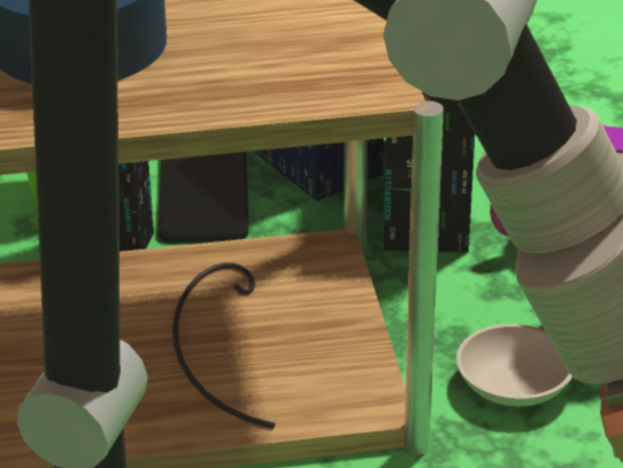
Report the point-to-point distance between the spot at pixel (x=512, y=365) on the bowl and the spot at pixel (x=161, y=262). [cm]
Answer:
~27.8 centimetres
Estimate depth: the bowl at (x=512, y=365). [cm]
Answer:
~127.8 centimetres
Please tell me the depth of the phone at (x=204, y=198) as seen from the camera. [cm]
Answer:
~144.7 centimetres
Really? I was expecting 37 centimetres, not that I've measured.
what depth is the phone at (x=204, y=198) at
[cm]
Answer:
~144.7 centimetres
